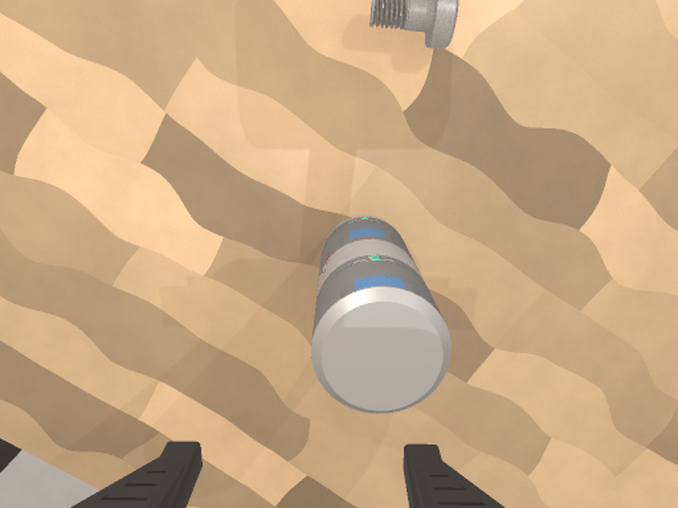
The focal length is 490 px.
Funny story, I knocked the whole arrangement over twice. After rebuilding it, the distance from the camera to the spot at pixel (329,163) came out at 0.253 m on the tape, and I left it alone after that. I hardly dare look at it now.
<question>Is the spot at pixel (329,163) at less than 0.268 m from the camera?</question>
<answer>Yes</answer>
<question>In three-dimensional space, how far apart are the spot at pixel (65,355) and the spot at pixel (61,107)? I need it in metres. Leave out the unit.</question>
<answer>0.139</answer>
